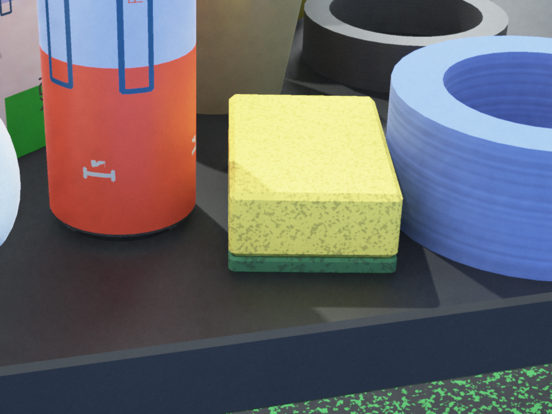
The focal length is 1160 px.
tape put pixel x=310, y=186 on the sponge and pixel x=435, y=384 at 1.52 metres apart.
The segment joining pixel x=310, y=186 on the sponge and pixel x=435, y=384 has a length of 1.52 metres.
